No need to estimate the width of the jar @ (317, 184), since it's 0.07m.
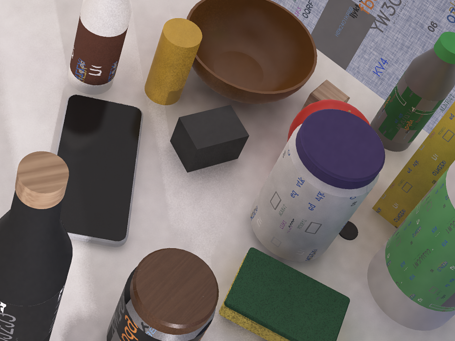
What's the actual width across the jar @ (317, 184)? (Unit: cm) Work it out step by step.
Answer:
Real size = 7.0 cm (your figure)
No estimate is needed, so the answer is 7.0 cm.
